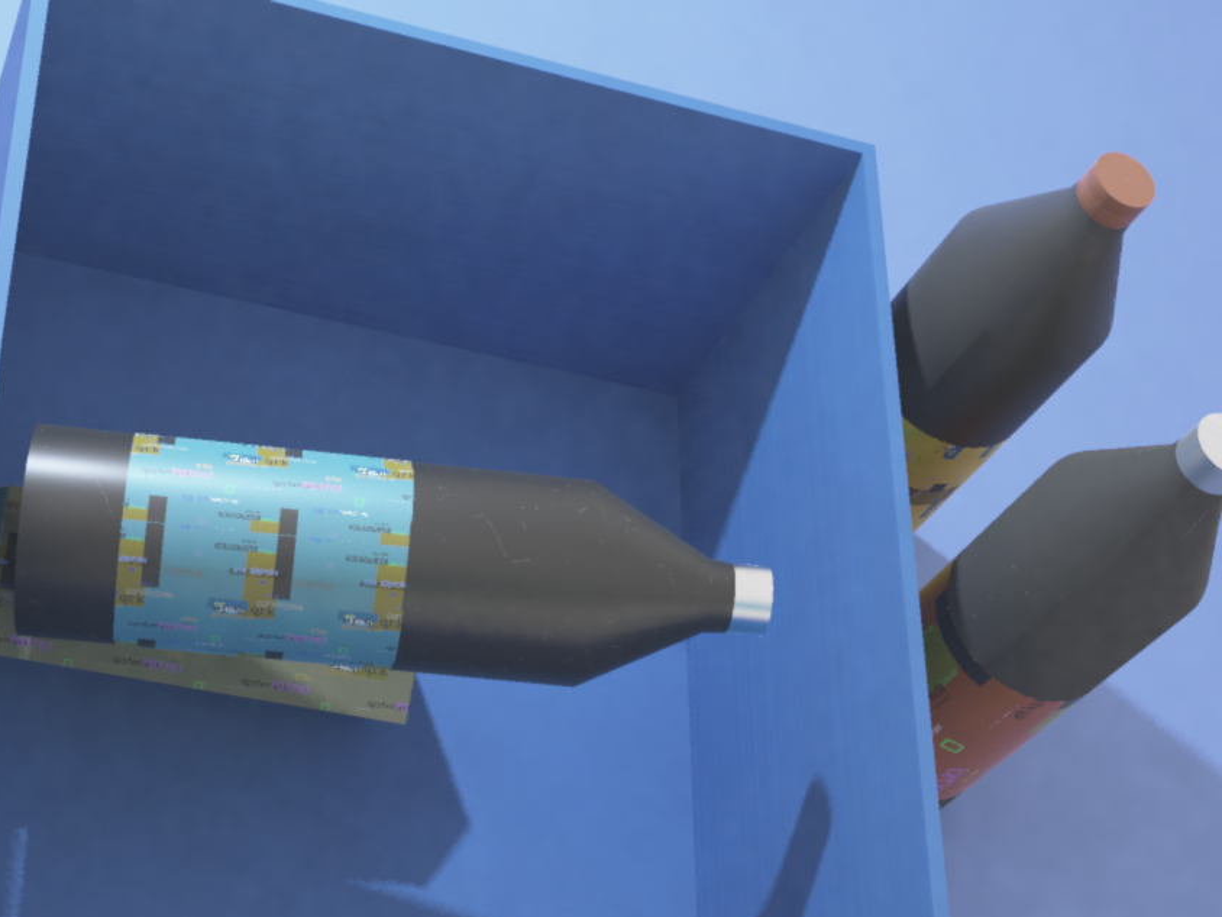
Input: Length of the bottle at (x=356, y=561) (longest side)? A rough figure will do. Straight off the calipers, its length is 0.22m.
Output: 0.22m
